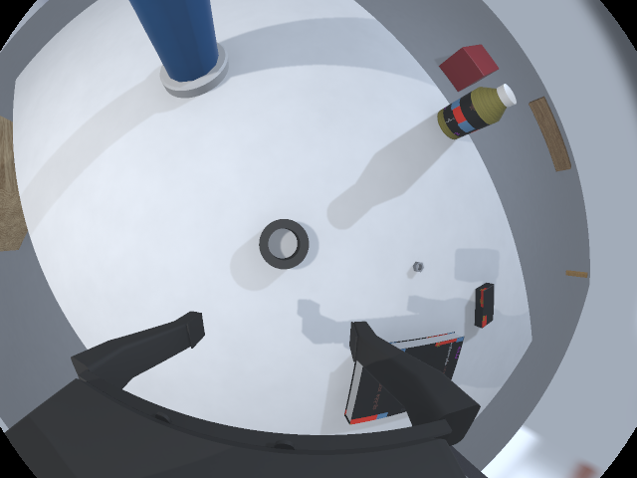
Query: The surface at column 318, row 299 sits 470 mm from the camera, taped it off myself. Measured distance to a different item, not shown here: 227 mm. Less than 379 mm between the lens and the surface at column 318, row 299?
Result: nope
